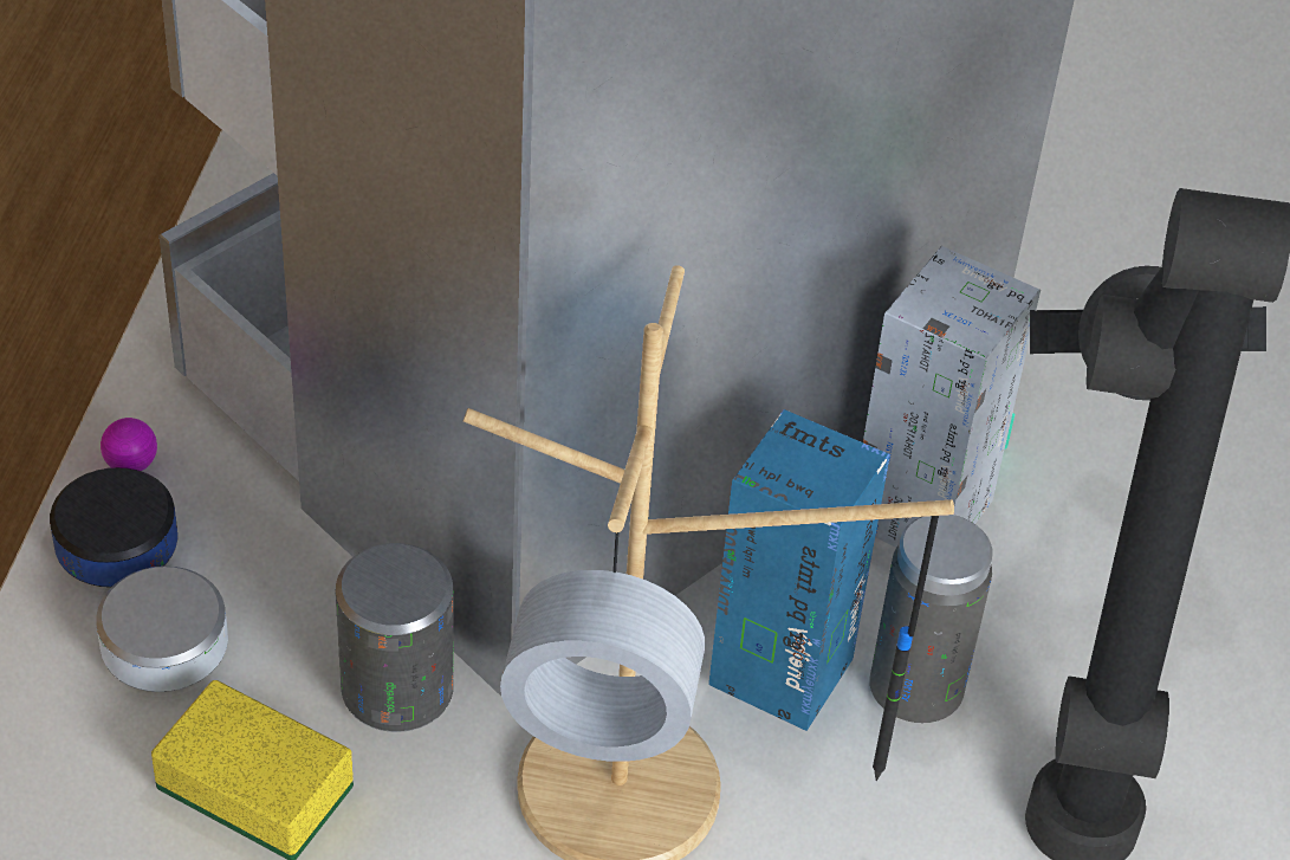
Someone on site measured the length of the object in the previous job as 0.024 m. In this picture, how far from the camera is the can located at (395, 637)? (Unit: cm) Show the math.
Actual size ≈ 12.5 cm
Edges: (393, 543), (397, 731)
Apparent size = √((397 - 393)² + (731 - 543)²) = 188 px
Focal length ≈ 2590 px
Depth = focal length × actual size / apparent size = 2590 × 12.5 / 188 = 172.2 cm
